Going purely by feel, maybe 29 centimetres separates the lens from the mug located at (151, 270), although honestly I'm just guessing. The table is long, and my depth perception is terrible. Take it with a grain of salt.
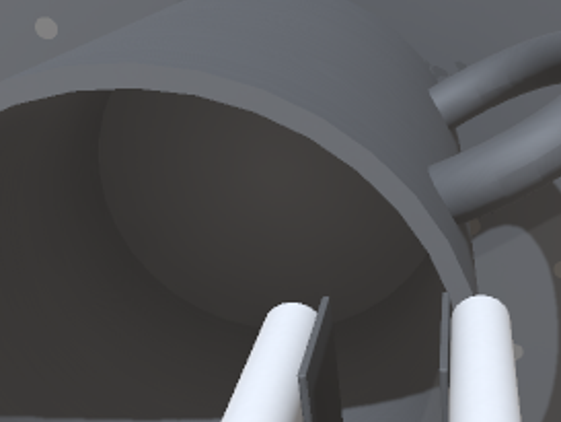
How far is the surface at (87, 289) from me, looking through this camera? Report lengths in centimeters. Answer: roughly 20 centimetres
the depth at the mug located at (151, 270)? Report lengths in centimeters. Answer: roughly 22.5 centimetres
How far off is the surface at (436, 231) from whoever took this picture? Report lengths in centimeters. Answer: roughly 11 centimetres
